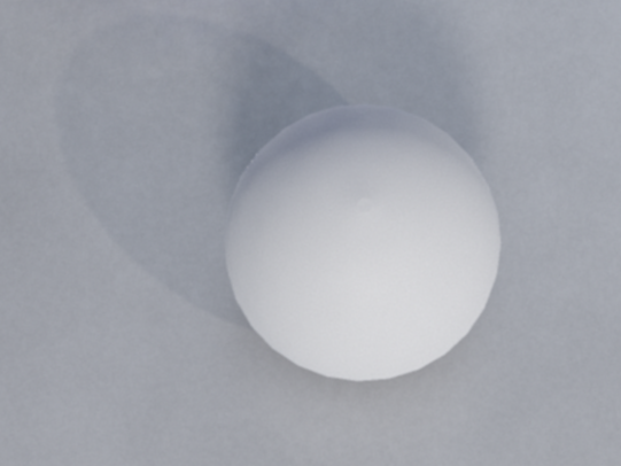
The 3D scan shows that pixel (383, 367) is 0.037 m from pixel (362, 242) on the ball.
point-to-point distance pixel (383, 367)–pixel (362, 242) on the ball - 0.037 m
